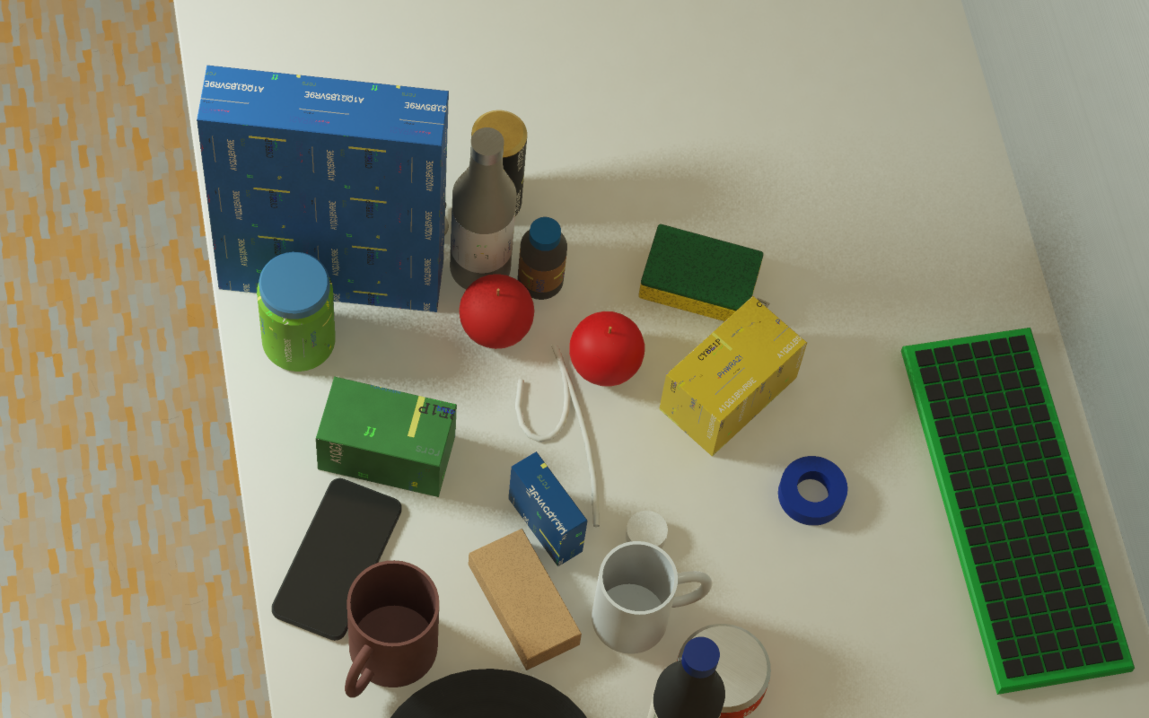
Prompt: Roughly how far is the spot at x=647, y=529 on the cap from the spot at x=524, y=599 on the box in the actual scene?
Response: 0.14m.

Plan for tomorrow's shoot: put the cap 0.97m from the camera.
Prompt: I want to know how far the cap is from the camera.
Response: 2.41m.

